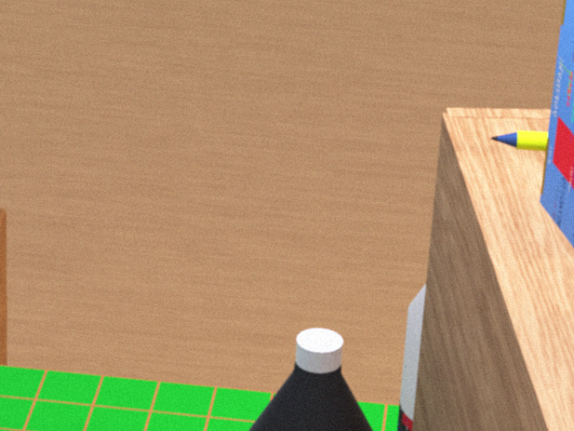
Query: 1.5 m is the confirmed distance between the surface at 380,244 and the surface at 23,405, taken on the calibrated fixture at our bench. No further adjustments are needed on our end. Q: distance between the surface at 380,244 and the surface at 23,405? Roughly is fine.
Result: 1.5 m
